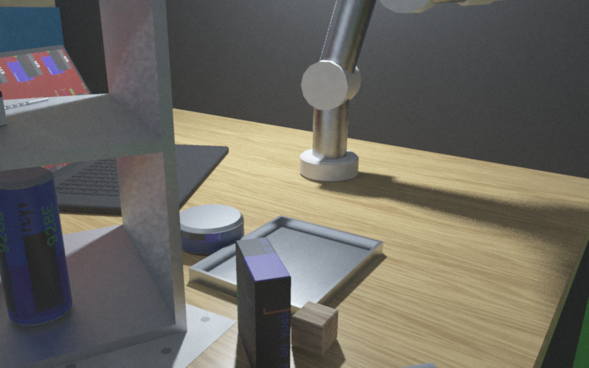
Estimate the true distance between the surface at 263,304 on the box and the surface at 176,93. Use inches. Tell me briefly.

Approximately 45.8 inches.

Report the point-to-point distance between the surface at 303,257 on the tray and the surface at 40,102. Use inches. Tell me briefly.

Just about 13.2 inches.

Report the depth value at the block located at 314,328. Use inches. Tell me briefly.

About 16.8 inches.

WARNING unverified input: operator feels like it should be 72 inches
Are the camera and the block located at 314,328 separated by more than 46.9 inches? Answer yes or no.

no

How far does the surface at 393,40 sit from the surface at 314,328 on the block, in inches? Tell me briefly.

About 29.8 inches.

